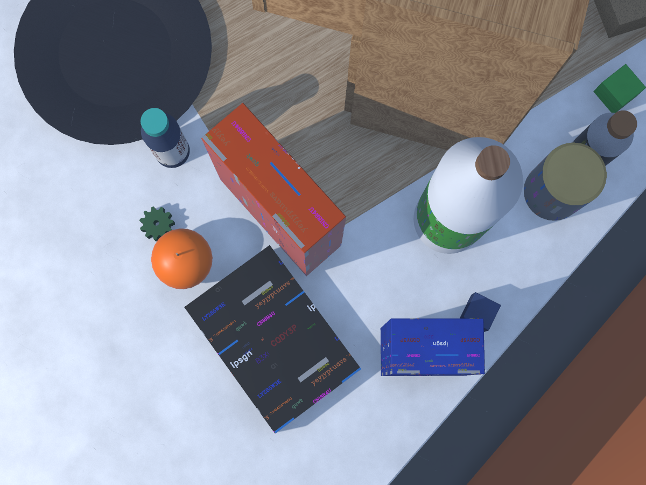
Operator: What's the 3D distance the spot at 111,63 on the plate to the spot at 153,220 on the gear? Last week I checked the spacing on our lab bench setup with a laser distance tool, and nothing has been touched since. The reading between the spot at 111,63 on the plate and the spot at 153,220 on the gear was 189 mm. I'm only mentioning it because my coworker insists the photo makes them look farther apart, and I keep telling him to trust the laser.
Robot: 189 mm
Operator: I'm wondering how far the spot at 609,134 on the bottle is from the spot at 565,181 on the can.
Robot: 64 mm
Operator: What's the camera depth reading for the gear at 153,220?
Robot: 1039 mm
